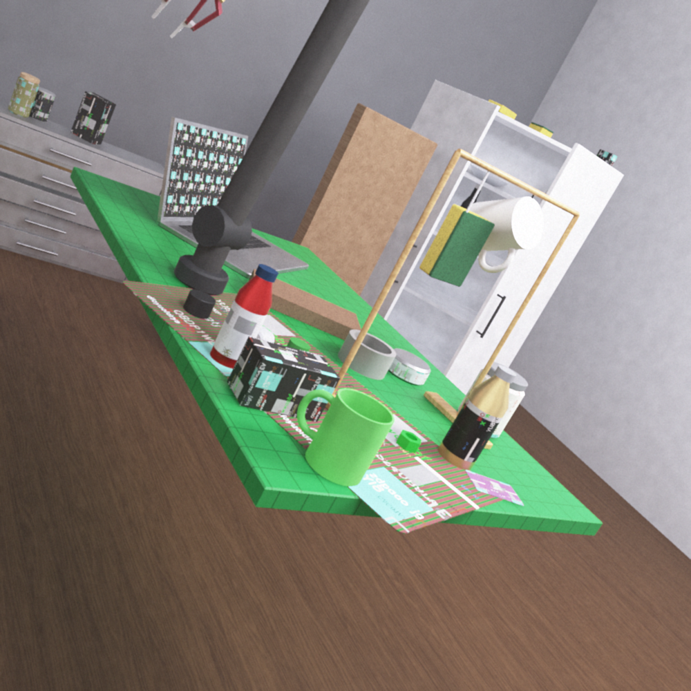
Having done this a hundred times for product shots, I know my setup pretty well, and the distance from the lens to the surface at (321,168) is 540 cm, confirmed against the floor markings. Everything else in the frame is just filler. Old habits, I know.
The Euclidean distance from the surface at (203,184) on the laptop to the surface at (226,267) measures 33.5 cm.
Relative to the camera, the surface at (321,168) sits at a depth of 540 cm.
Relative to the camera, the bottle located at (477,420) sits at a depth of 137 cm.
